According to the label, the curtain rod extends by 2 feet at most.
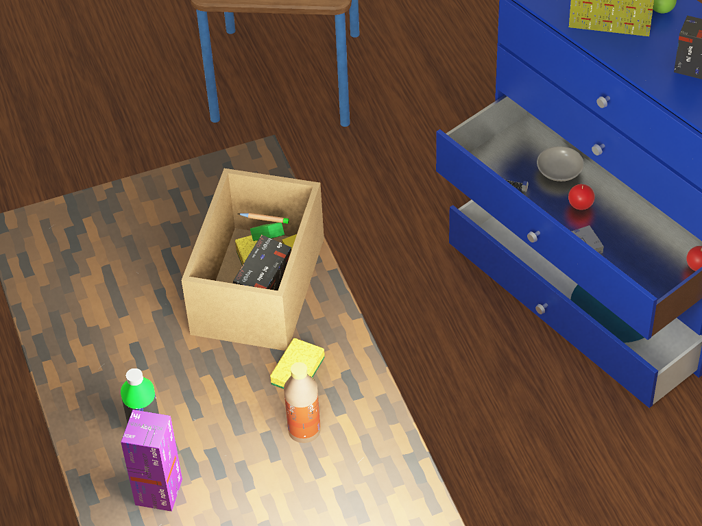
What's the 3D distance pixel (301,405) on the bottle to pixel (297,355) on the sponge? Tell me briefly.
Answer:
approx 0.7 feet
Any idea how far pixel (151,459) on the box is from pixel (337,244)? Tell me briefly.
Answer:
Close to 5.9 feet.
